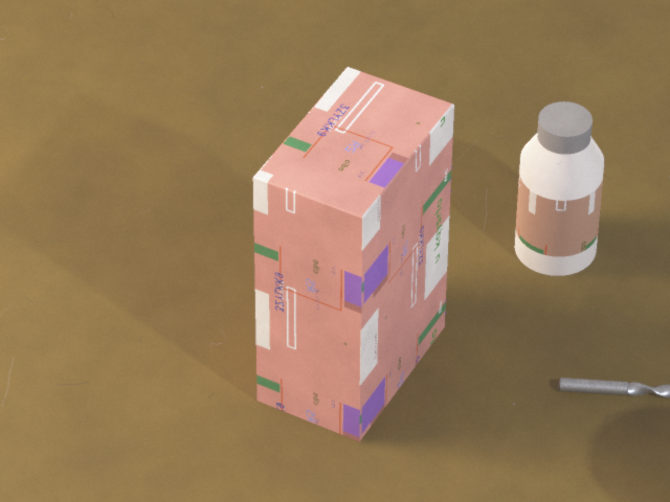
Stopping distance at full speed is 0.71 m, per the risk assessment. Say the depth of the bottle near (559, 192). around 1.64 m
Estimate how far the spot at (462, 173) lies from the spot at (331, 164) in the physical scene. around 0.26 m
